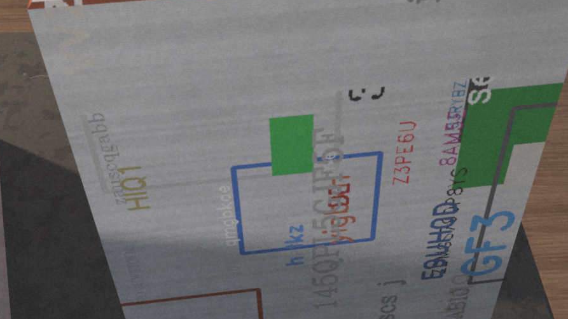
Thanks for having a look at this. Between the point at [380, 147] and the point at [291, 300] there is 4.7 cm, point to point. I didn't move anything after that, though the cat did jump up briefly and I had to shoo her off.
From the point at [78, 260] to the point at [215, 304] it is 11 cm.
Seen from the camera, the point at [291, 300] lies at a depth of 15.9 cm.
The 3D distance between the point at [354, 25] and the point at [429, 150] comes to 3.2 cm.
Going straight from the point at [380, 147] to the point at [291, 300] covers 4.7 cm.
